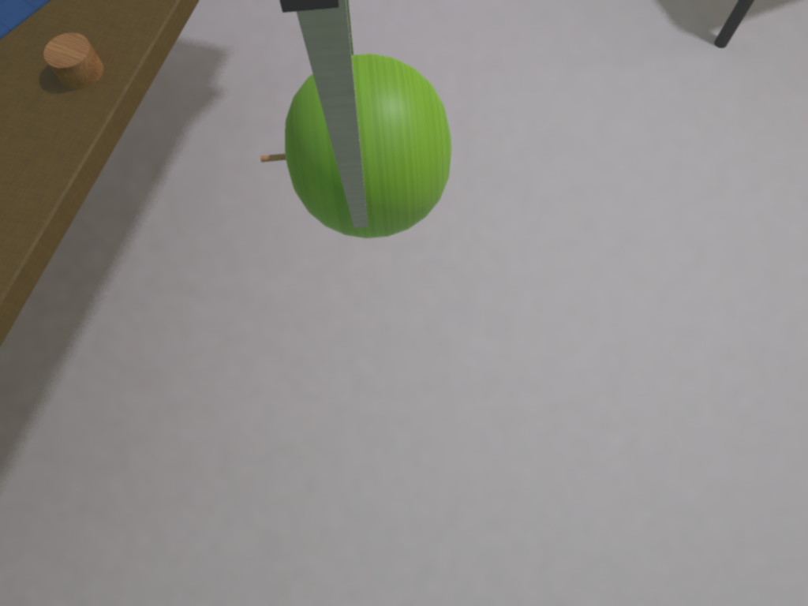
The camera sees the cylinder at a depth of 56.1 centimetres.
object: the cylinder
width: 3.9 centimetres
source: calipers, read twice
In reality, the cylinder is 3.9 centimetres wide.
